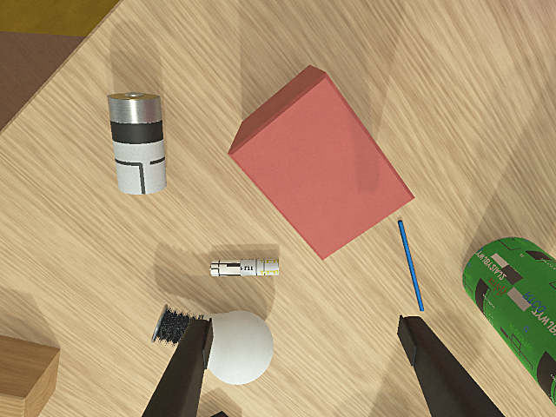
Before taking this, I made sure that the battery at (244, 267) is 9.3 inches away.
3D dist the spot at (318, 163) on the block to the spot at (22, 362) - 10 inches
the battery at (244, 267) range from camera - 9.3 inches
